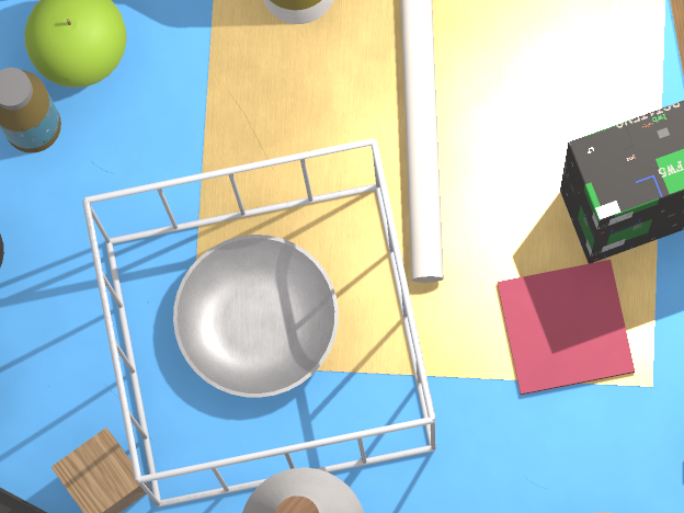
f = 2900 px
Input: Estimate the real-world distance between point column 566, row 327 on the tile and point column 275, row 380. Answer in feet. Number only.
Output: 0.7
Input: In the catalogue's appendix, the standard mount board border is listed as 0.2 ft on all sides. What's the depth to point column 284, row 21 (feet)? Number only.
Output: 7.6
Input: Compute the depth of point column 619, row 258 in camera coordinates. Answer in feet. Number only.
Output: 7.4
